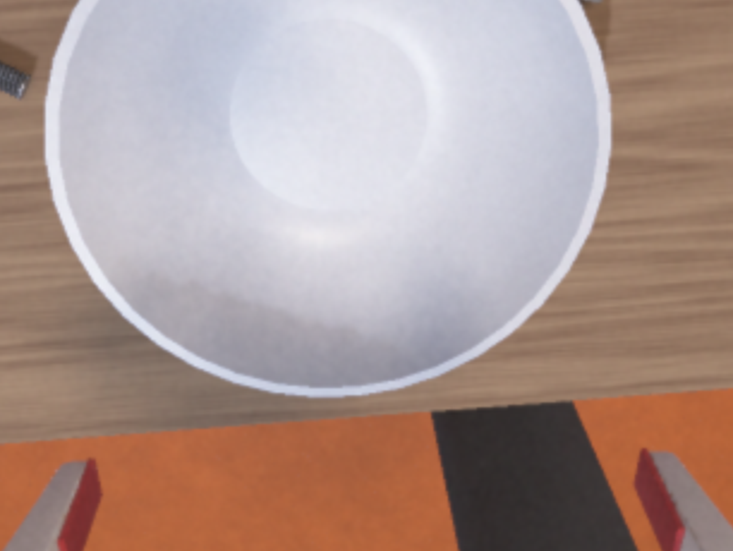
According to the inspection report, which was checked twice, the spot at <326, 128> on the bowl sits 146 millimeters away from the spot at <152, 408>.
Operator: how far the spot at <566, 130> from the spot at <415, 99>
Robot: 55 millimeters
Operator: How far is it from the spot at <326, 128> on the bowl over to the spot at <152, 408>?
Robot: 146 millimeters
